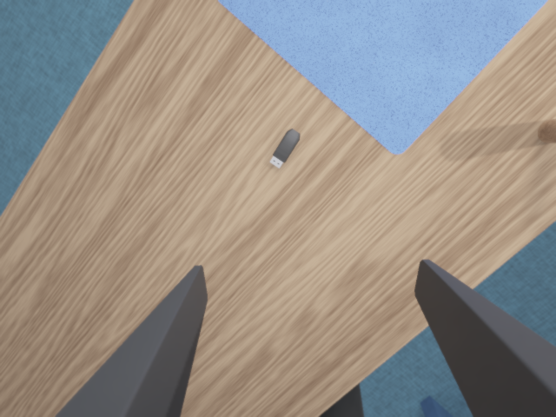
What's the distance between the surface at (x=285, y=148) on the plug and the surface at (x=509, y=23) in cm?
26 centimetres
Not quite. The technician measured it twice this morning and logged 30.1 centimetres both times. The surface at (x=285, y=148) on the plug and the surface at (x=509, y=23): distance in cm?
30.1 centimetres
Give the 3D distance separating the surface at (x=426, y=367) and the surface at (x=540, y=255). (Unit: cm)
71 centimetres
